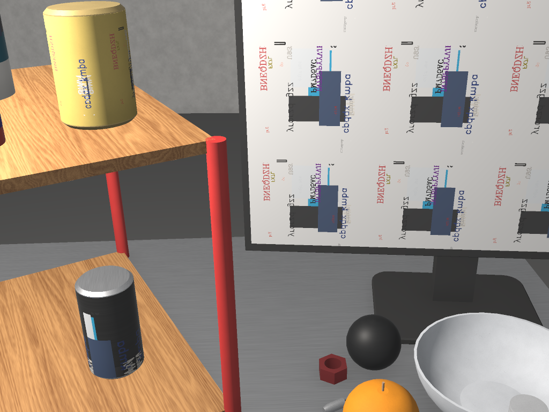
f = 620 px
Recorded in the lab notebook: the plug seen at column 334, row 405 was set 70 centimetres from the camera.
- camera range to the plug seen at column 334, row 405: 70 centimetres
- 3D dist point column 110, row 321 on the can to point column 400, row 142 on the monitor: 40.9 centimetres
